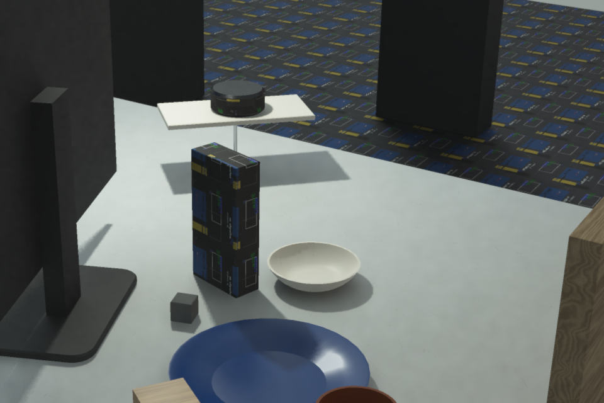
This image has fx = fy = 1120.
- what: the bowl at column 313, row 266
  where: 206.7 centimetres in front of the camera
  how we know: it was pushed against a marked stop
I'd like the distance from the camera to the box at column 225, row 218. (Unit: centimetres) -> ~191.9 centimetres
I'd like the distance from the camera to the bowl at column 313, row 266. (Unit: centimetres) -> 206.7 centimetres
